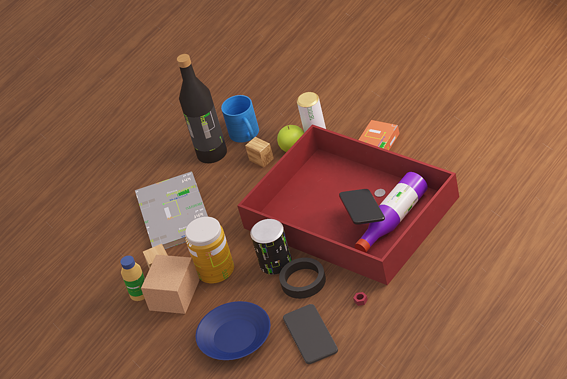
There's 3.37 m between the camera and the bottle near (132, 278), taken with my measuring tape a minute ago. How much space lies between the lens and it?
3.37 m
